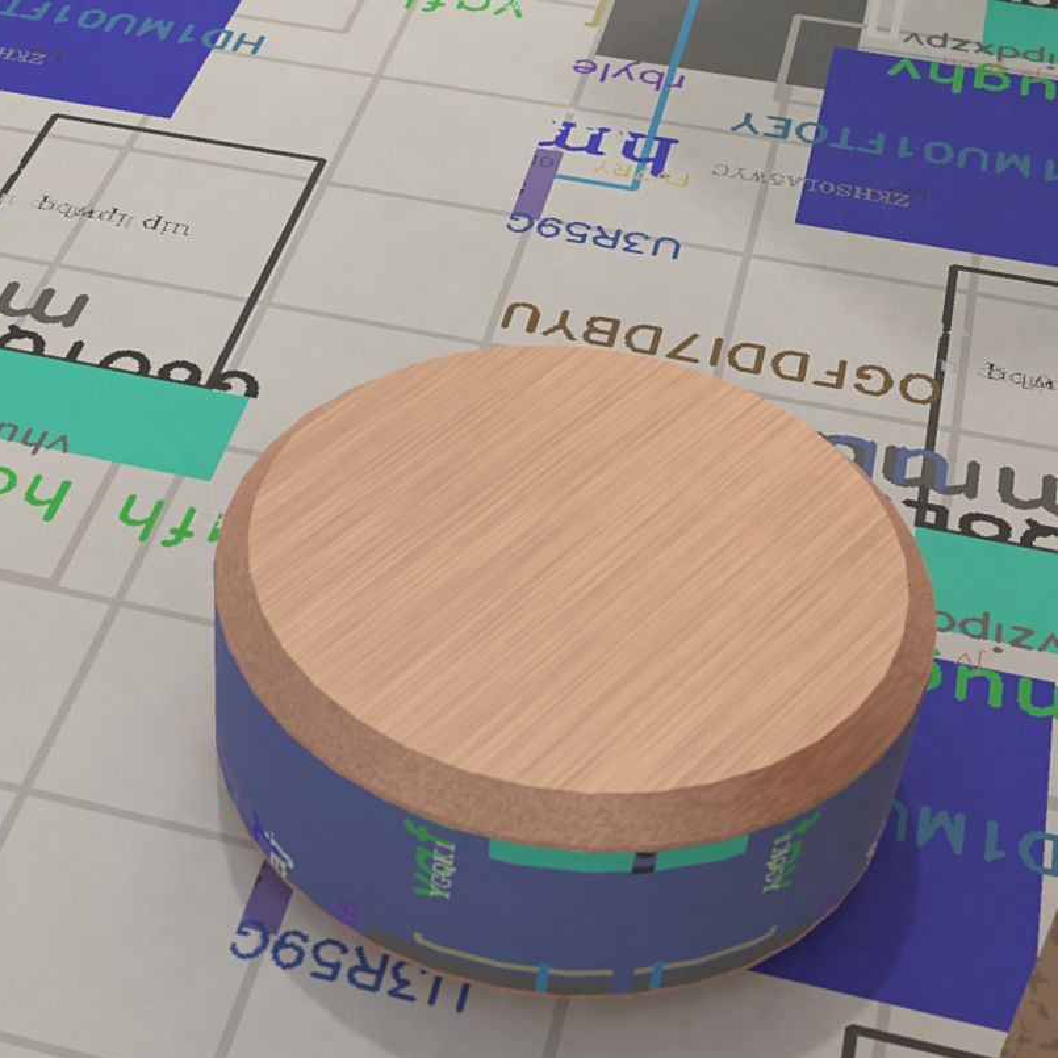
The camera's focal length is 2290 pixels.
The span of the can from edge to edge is 0.081 metres.
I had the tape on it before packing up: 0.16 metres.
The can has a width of 0.16 metres.
